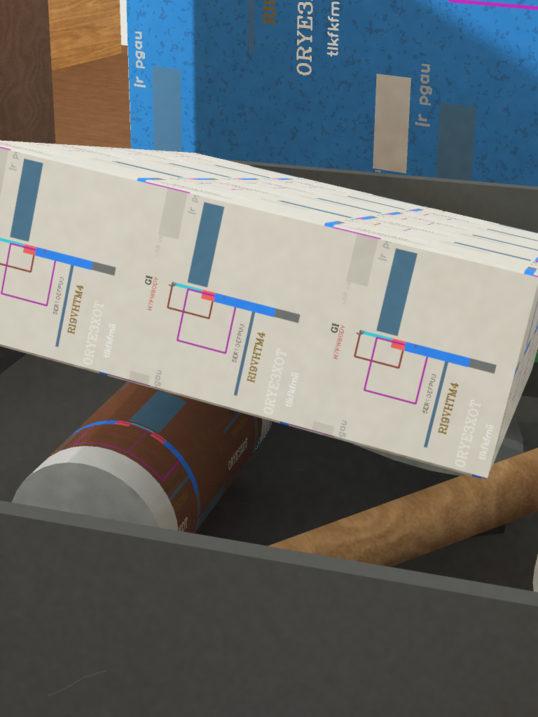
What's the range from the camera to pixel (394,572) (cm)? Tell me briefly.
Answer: Maybe 34.1 cm.
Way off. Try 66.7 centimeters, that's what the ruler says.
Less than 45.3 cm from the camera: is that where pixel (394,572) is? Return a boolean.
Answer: False
